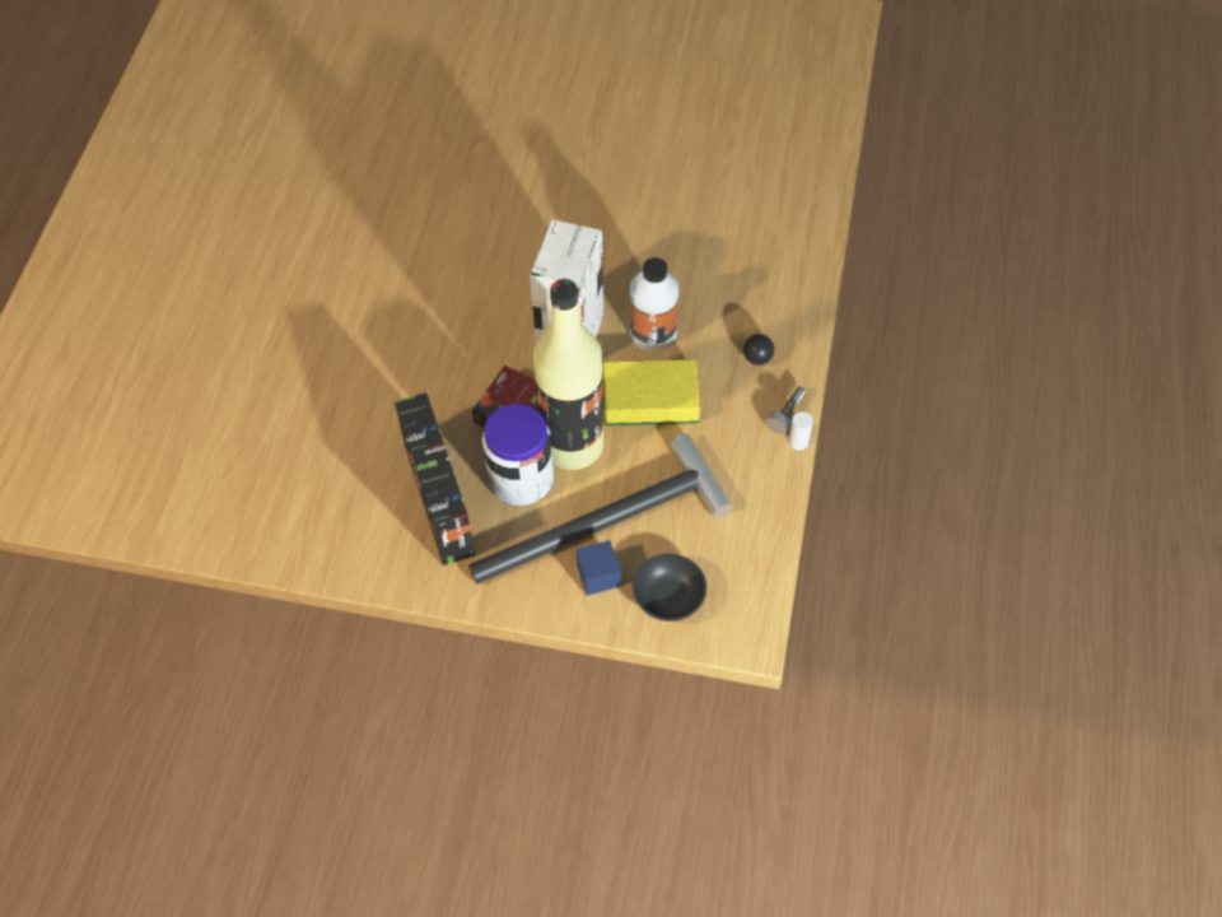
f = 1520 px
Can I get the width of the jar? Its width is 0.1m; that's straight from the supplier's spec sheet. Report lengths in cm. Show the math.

Real size ≈ 10.0 cm (given)
Answer: 10.0 cm
